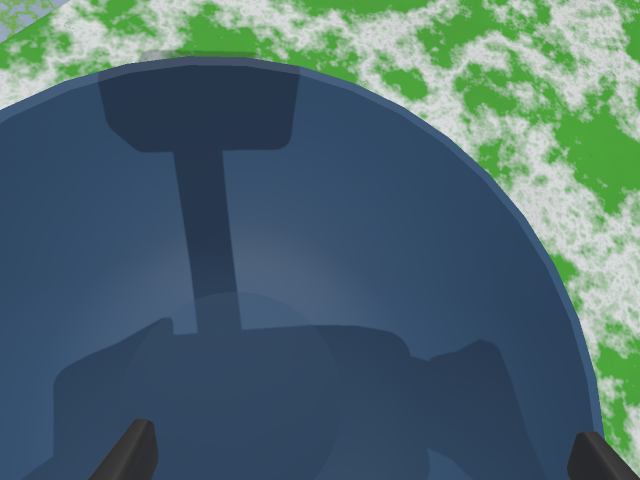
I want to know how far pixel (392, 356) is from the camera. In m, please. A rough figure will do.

0.18

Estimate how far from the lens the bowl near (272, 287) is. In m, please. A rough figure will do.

0.19

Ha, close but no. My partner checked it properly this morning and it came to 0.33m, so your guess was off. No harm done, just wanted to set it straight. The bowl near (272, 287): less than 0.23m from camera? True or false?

false

